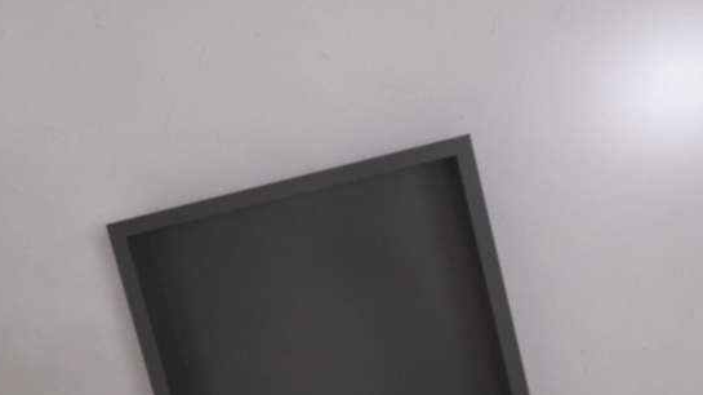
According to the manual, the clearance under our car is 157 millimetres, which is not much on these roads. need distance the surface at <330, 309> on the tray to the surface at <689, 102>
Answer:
183 millimetres
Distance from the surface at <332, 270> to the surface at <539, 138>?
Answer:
110 millimetres
